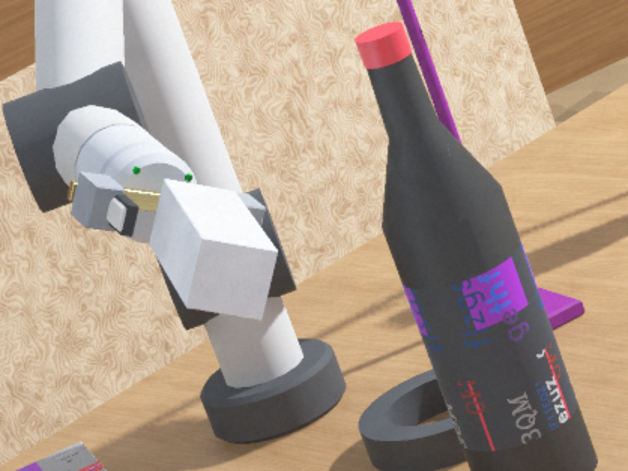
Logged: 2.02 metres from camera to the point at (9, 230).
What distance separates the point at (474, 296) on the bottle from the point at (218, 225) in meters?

0.13

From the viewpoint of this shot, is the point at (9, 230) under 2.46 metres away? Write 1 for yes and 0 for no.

1

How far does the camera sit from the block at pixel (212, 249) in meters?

1.4

